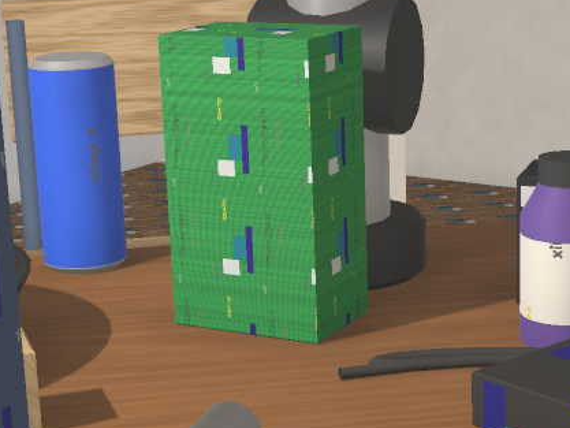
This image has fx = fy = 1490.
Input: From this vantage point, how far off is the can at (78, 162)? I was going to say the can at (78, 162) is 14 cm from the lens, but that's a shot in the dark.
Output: 92 cm
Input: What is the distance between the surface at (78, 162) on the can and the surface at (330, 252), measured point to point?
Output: 20 cm
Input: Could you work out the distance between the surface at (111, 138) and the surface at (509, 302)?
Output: 27 cm
